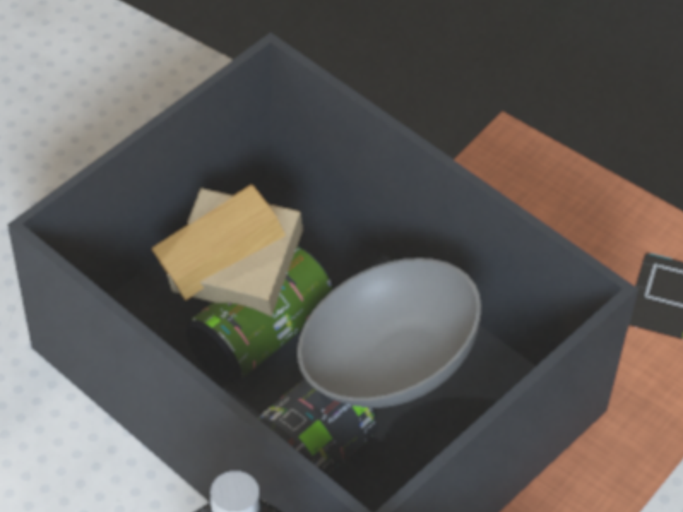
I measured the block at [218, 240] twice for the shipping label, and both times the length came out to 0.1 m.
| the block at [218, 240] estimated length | 0.1 m |
